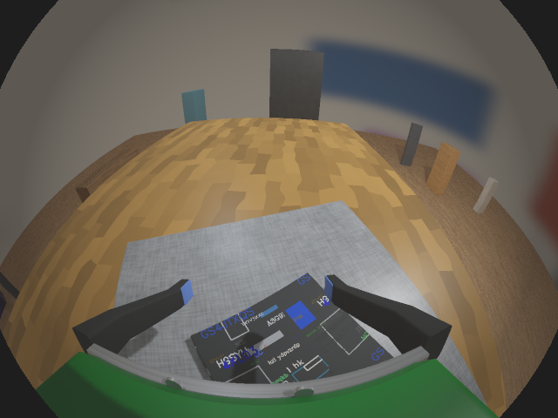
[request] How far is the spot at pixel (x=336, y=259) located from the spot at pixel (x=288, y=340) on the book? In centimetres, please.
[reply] About 12 centimeters apart.
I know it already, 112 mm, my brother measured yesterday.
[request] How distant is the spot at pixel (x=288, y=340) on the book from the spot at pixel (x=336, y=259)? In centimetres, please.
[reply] You said it's 11.2 centimeters.
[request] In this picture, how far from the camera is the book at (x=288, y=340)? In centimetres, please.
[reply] 12.9 centimeters.
